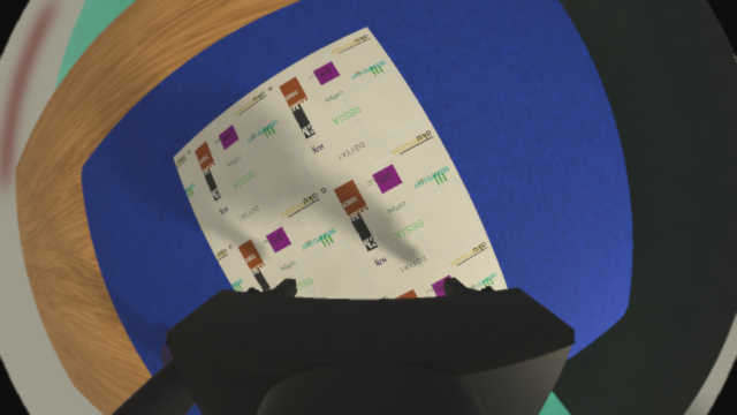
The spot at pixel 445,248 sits 7 inches from the camera.
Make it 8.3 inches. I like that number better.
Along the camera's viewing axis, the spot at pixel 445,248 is 7 inches out.
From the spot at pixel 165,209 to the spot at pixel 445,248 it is 10.2 inches.
